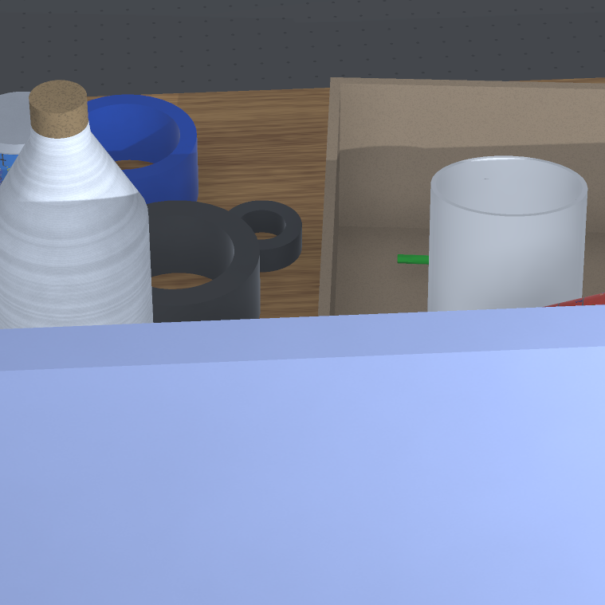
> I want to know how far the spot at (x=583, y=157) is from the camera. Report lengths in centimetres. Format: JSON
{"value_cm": 171.9}
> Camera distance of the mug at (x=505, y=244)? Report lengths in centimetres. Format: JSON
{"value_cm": 150}
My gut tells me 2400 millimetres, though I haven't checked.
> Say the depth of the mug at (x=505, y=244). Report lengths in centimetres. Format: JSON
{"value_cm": 150}
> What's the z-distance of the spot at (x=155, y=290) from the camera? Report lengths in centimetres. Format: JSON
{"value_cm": 163.9}
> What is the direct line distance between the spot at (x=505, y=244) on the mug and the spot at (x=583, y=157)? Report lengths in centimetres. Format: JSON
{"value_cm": 23.8}
